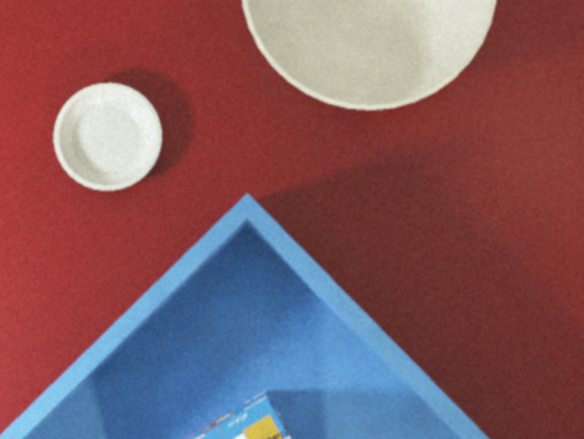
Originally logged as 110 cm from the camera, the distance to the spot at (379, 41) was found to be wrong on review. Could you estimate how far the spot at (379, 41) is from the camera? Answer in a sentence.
The camera is 109.3 cm from the spot at (379, 41).
